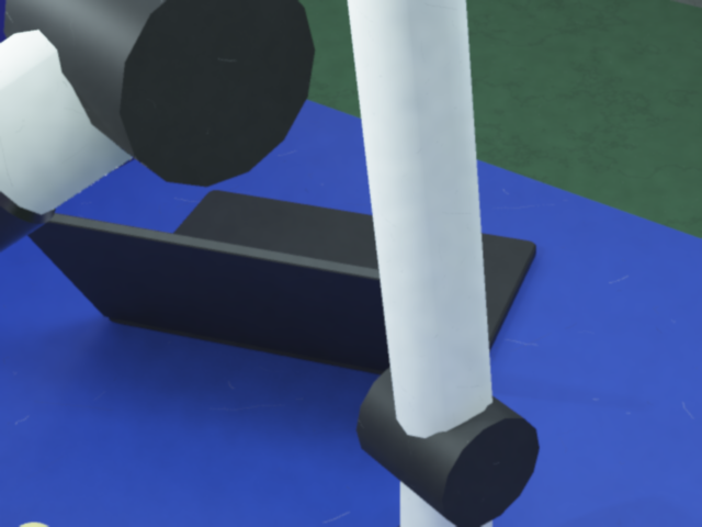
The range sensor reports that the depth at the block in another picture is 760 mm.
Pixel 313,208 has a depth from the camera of 1422 mm.
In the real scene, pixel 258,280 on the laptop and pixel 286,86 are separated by 577 mm, point to point.
